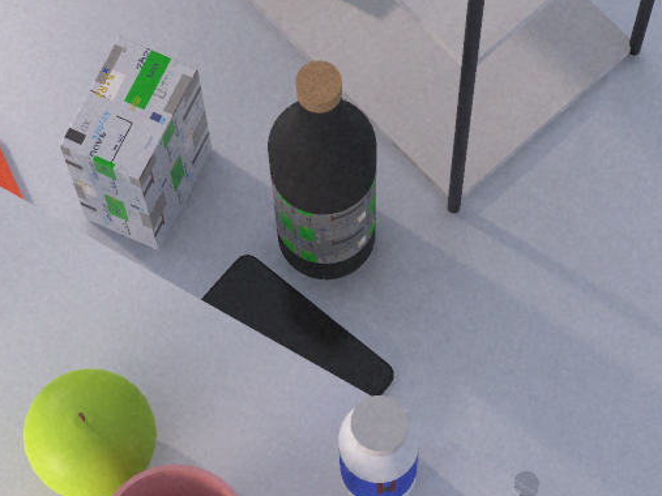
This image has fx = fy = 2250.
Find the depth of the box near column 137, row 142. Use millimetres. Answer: 1603 millimetres.
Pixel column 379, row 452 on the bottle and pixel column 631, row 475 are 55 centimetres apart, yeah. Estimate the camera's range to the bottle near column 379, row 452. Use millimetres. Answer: 1160 millimetres.
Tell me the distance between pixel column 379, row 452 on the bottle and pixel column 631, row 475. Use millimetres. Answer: 550 millimetres.
